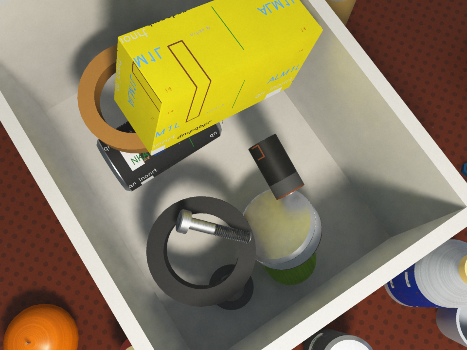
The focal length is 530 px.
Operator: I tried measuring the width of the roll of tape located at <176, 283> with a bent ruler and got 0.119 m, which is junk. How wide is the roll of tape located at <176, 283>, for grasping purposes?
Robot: Approximately 0.111 m.
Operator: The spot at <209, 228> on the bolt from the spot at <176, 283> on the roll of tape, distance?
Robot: About 0.07 m apart.
